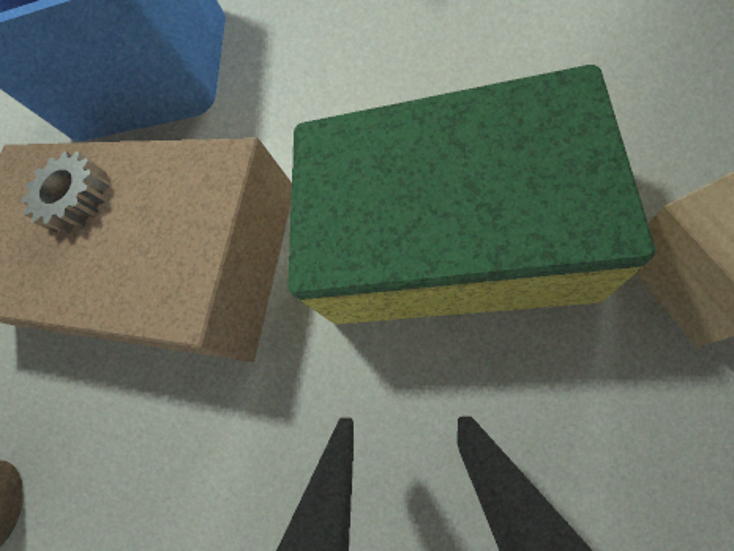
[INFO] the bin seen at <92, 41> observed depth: 160 mm
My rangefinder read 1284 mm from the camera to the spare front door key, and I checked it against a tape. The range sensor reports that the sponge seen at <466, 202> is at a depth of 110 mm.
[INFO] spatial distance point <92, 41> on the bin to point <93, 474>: 169 mm
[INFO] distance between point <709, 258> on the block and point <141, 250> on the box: 162 mm
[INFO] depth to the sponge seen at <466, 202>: 110 mm
